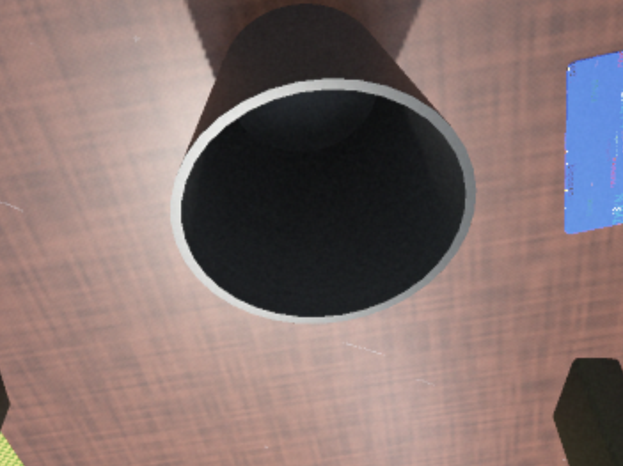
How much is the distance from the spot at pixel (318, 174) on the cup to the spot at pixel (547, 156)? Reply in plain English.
My estimate is 98 millimetres.

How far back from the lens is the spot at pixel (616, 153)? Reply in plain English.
Estimated at 316 millimetres.

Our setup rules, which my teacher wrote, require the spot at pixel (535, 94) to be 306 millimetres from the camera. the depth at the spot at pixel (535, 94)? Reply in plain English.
296 millimetres from the camera.

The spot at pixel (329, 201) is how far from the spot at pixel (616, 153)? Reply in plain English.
Around 126 millimetres.

